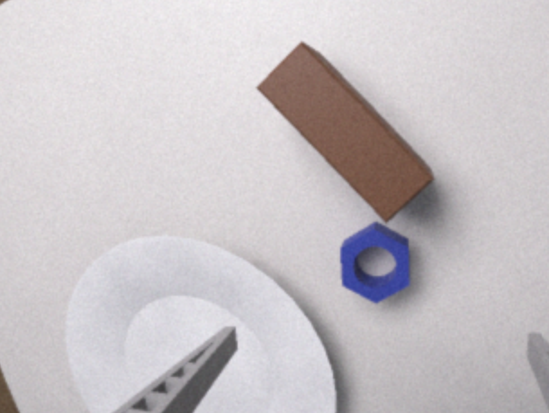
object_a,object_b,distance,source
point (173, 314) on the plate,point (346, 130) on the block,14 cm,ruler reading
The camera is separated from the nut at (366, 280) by 22 cm.
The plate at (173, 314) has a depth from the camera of 26 cm.
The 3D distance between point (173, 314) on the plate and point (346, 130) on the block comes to 14 cm.
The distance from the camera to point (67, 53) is 25 cm.
